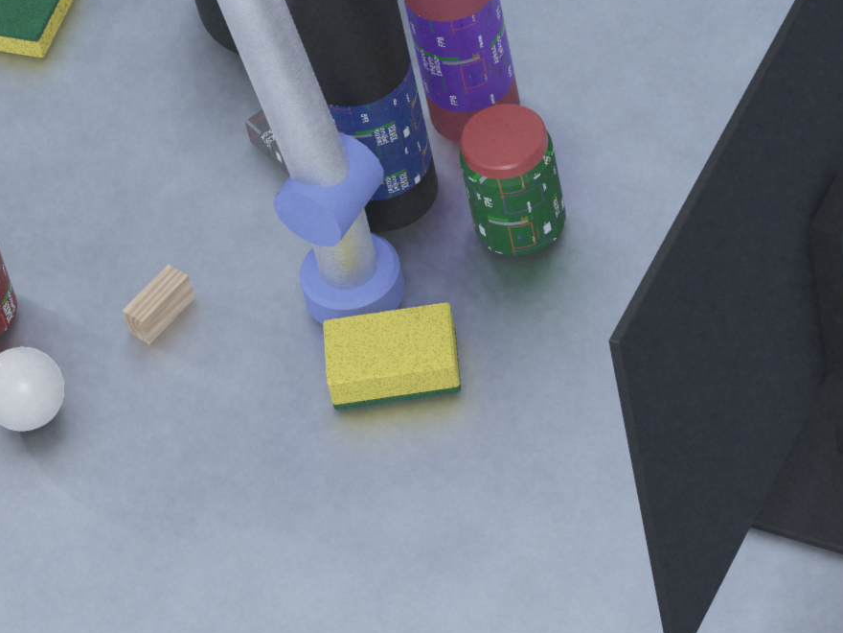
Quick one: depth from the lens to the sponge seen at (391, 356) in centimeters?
345 centimeters
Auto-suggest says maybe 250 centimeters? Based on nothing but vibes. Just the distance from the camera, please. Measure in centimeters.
345 centimeters
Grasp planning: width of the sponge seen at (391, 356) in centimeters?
7 centimeters
